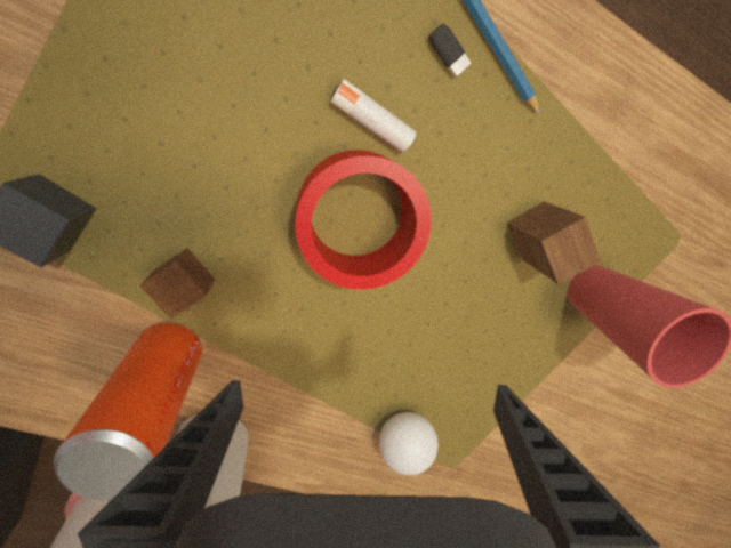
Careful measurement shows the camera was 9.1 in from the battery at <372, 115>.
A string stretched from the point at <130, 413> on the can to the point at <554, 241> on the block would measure 9.7 in.
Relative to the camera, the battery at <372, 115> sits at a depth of 9.1 in.
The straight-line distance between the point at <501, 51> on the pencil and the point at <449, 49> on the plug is 1.3 in.
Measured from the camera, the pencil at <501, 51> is 9.2 in away.
